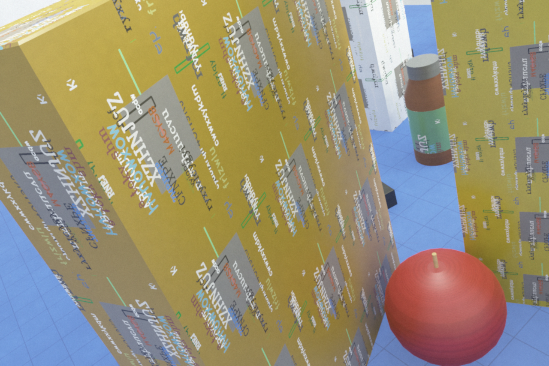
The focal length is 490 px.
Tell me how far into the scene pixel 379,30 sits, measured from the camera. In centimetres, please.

52.3

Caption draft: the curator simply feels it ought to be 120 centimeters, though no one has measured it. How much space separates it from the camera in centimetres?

52.3

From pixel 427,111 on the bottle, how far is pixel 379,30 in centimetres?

11.7

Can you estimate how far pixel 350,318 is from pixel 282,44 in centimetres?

16.9

